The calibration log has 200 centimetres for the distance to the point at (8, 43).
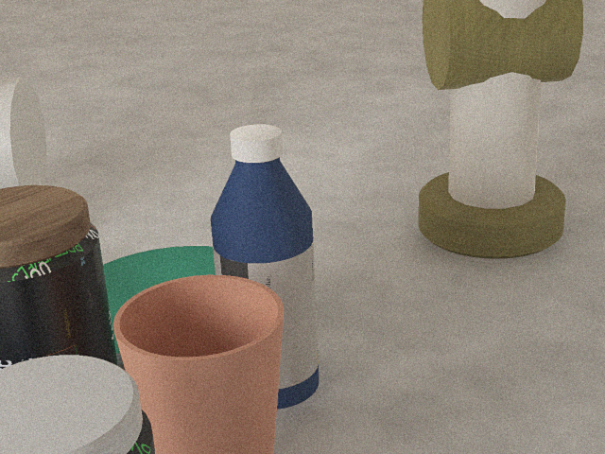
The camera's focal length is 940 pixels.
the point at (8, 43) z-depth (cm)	200
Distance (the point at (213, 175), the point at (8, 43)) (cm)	95.9
